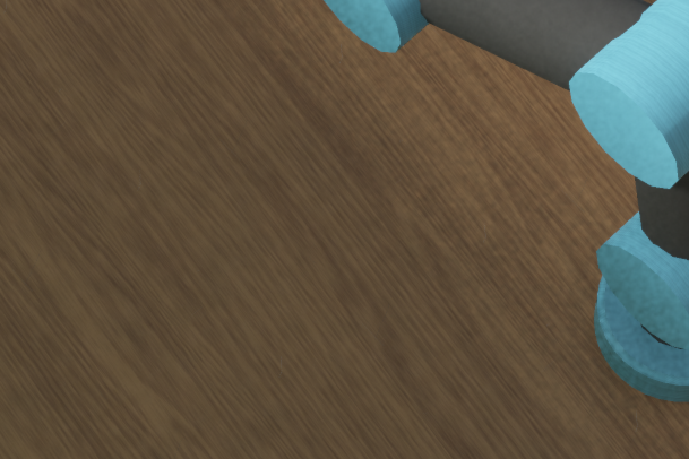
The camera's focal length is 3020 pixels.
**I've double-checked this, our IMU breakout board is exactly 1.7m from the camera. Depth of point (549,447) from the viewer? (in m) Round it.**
1.8m

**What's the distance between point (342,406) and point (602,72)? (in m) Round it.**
0.3m

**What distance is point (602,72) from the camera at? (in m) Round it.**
1.6m

